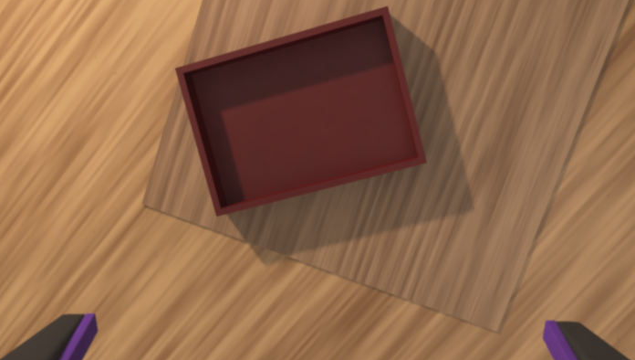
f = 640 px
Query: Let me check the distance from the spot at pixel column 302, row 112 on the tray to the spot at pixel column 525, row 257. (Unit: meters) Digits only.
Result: 0.145
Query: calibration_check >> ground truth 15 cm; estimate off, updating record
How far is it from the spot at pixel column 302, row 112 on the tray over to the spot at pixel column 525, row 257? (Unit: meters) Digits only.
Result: 0.15
